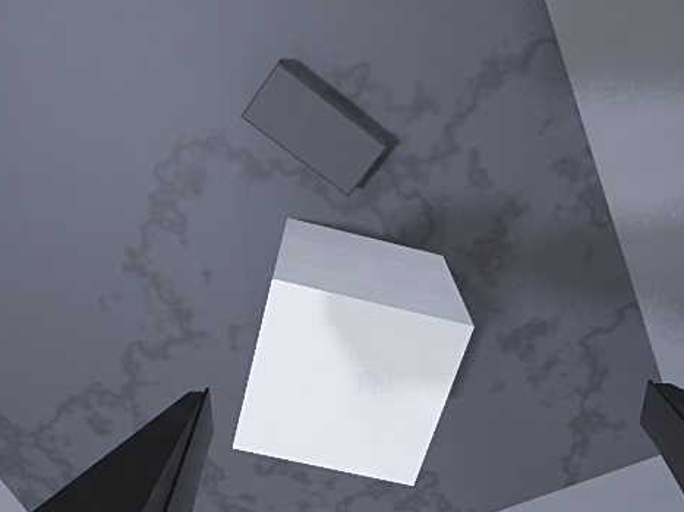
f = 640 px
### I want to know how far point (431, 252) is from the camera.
22.1 centimetres

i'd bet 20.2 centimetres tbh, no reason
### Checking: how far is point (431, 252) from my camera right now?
22.1 centimetres

